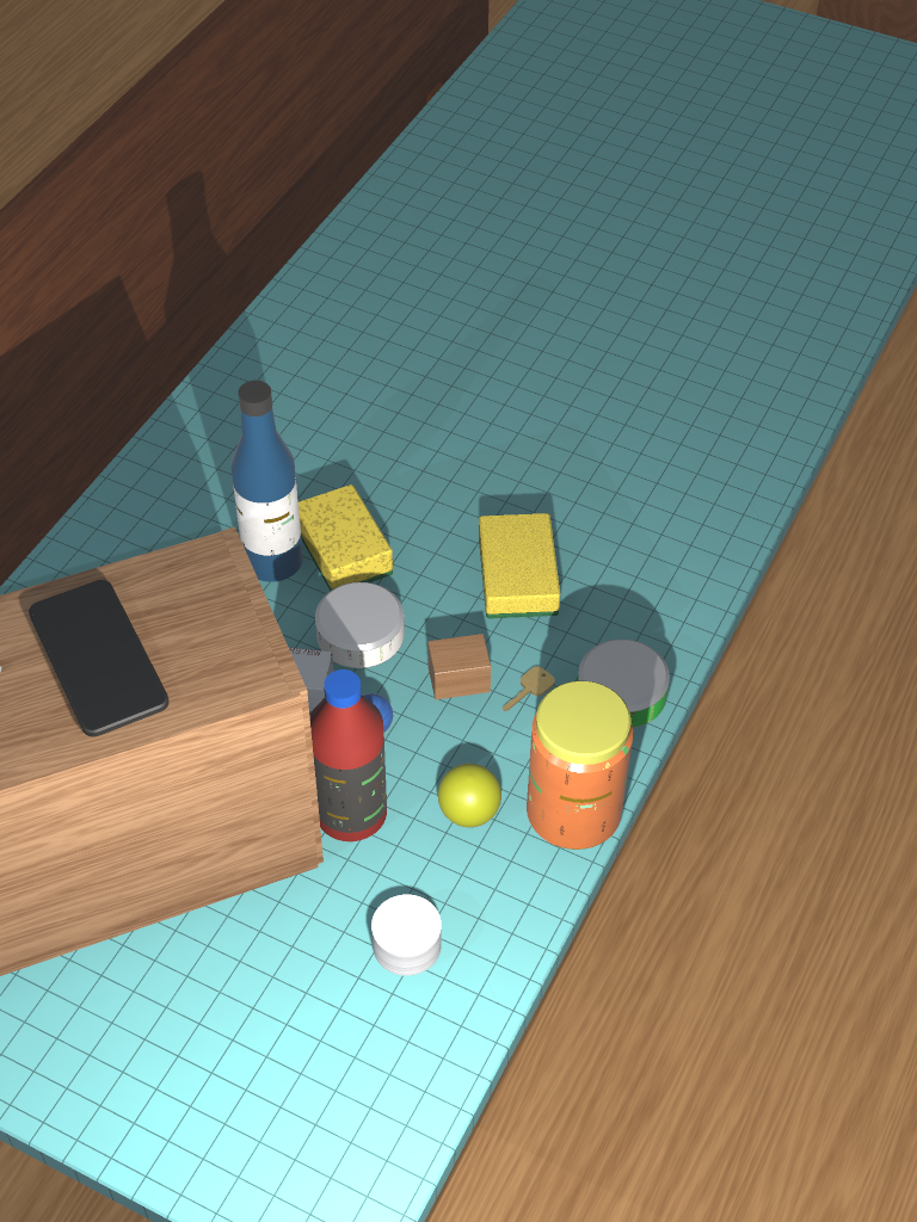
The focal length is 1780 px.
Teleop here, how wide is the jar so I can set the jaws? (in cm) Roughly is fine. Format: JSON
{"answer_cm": 8}
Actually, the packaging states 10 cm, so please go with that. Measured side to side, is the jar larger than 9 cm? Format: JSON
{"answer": true}
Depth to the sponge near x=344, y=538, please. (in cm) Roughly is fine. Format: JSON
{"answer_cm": 216}
